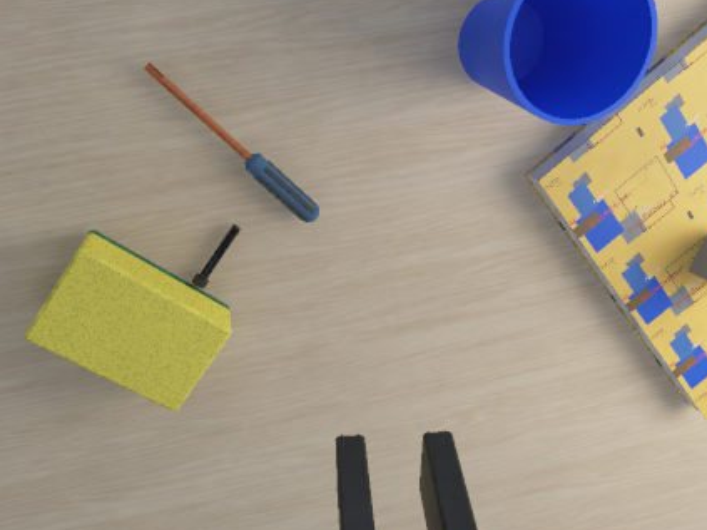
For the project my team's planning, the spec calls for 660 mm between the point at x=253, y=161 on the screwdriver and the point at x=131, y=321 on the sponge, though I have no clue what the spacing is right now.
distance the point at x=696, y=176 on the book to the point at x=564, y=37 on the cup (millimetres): 137
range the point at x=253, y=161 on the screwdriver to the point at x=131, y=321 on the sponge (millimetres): 115
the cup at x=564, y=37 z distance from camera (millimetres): 368
